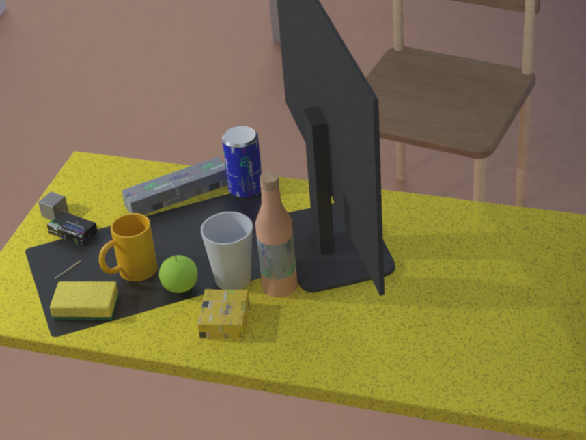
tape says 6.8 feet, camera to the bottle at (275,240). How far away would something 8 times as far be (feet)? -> 54.4 feet
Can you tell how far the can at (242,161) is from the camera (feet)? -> About 7.6 feet
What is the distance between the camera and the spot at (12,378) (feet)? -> About 11 feet
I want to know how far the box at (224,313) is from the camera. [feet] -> About 6.8 feet
